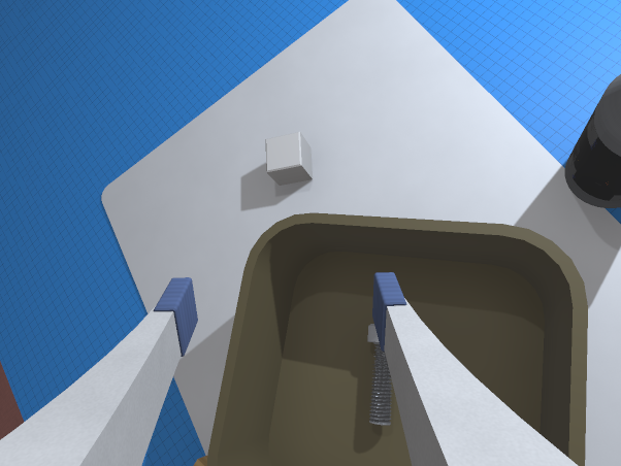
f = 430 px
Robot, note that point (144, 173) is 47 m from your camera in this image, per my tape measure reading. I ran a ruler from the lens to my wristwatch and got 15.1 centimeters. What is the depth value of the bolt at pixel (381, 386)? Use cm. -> ~31.1 centimeters.
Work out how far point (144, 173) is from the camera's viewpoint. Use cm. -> That 47 m doesn't fit this picture. I'd estimate 46.7 centimeters.
